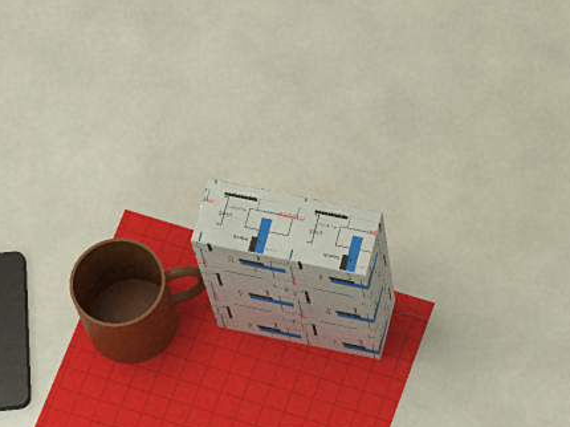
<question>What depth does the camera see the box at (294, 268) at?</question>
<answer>The box at (294, 268) sits about 7.6 ft away.</answer>
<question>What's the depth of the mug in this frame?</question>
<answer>I'd estimate 8.2 ft.</answer>
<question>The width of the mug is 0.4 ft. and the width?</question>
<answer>You said it's 0.4 ft.</answer>
